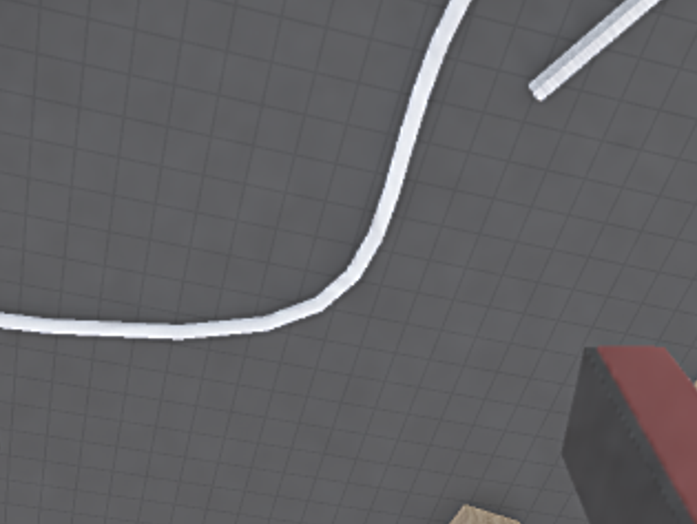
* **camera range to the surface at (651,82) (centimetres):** 21
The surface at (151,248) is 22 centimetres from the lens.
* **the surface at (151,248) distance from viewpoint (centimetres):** 22
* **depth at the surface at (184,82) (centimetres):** 20
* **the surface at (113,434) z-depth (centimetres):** 25
